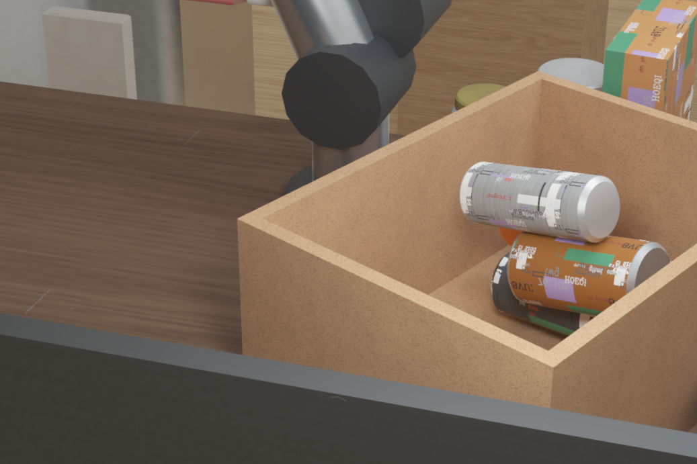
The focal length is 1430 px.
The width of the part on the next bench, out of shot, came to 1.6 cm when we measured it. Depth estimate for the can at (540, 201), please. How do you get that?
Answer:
Physical span ≈ 5.1 cm
Edges: (534, 232), (544, 169)
Apparent span = √((544 − 534)² + (232 − 169)²) = 64 px
Depth = focal length × physical span / apparent span = 1430 × 5.1 / 64 = 114.0 cm
